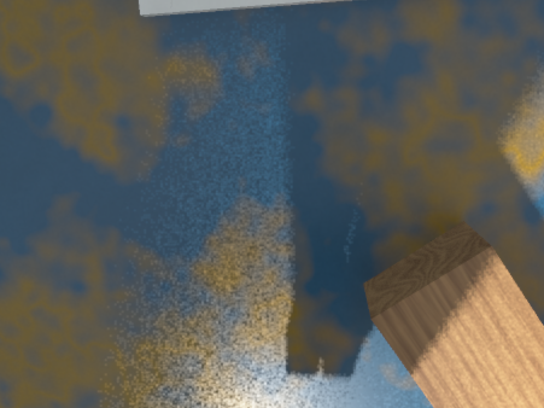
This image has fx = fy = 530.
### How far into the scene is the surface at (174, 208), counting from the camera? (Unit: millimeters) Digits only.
142

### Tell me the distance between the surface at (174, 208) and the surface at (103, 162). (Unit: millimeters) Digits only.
22

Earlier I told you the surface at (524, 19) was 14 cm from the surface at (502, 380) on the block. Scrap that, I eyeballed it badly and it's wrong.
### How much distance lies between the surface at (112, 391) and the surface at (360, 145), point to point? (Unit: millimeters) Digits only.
102

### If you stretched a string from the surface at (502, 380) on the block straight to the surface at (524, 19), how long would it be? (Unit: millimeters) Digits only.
85

